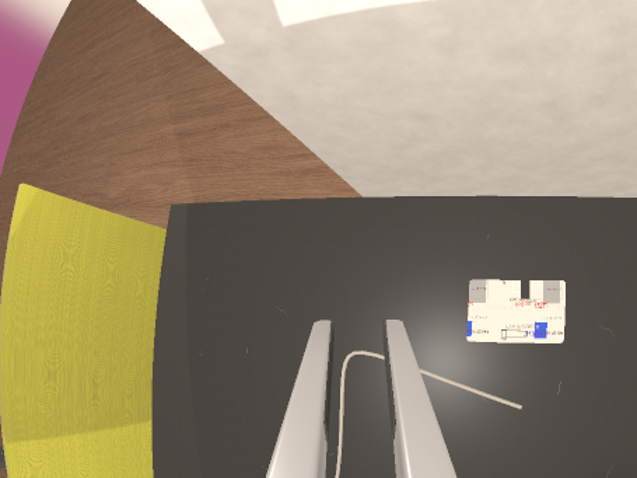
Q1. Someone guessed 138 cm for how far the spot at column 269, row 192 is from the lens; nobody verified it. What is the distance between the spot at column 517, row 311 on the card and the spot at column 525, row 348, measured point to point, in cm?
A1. 3 cm

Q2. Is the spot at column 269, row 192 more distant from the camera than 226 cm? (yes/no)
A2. no

